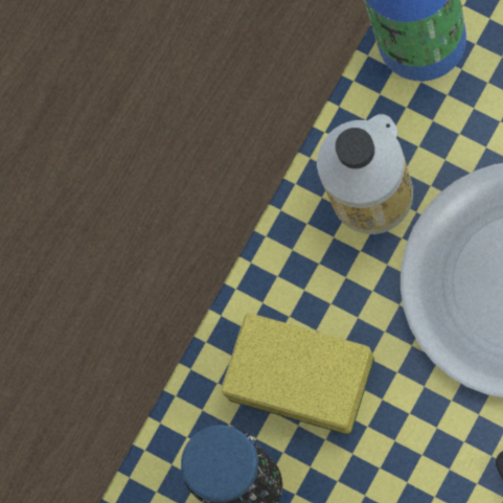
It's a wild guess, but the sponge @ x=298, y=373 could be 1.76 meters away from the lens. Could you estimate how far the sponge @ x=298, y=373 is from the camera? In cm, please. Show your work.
Actual size ≈ 7.2 cm
Opposite edges: (285, 416), (310, 330)
Apparent size = √((310 − 285)² + (416 − 330)²) = 90 px
Focal length ≈ 2310 px
Depth = focal length × actual size ÷ apparent size = 2310 × 7.2 ÷ 90 = 184.8 cm
